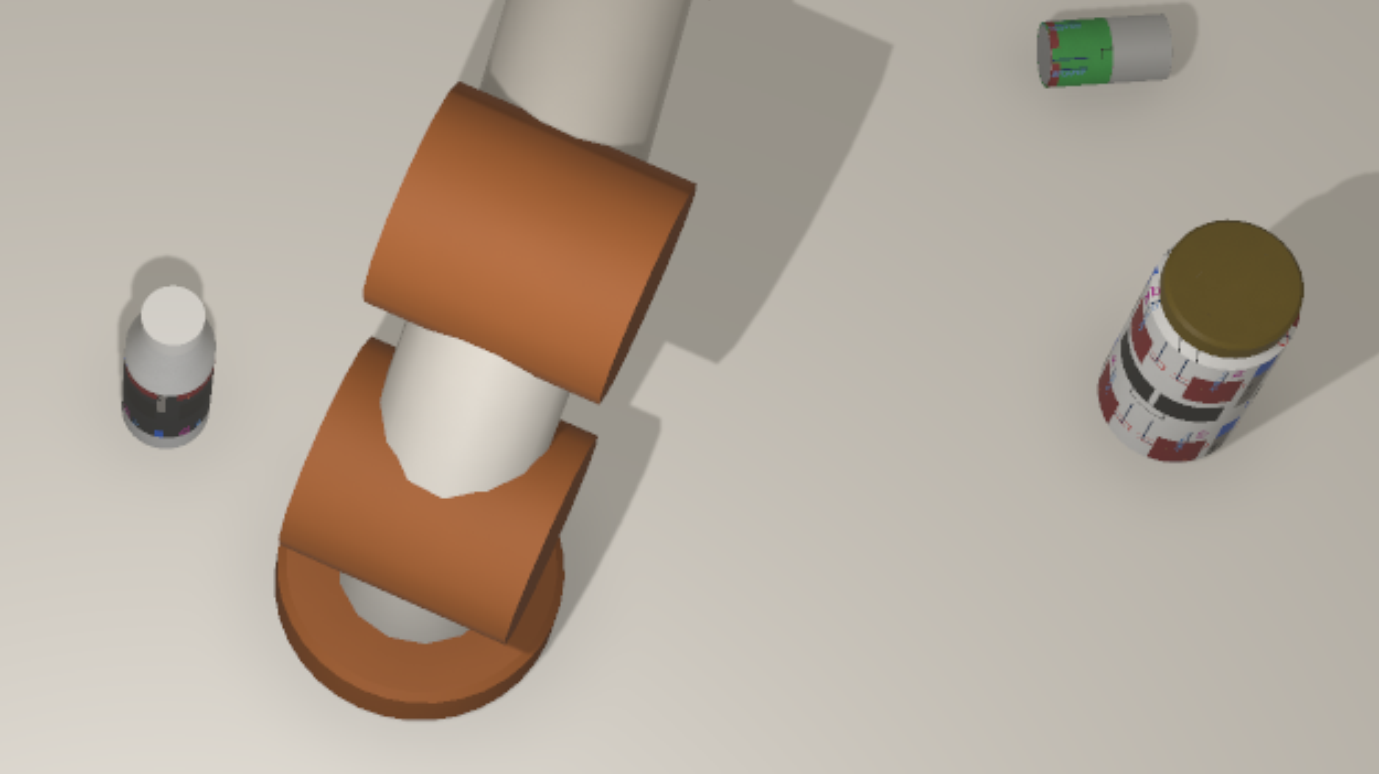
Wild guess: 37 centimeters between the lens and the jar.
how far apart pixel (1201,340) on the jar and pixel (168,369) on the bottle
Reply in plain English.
Going straight from pixel (1201,340) on the jar to pixel (168,369) on the bottle covers 48 centimeters.

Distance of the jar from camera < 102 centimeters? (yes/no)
No.

